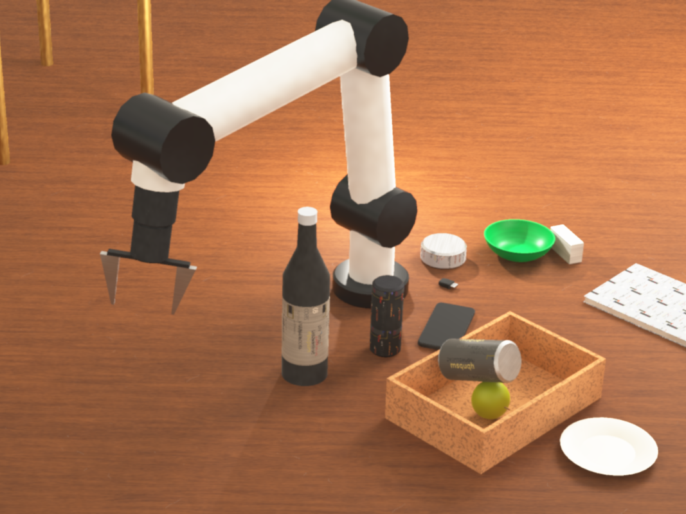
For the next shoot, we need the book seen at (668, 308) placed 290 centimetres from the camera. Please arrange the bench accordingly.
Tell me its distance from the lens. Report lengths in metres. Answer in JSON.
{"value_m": 2.76}
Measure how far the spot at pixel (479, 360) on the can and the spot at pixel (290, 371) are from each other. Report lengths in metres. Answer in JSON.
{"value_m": 0.32}
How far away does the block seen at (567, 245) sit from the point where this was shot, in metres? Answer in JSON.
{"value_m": 2.9}
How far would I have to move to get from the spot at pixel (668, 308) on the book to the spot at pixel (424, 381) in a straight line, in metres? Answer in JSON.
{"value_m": 0.54}
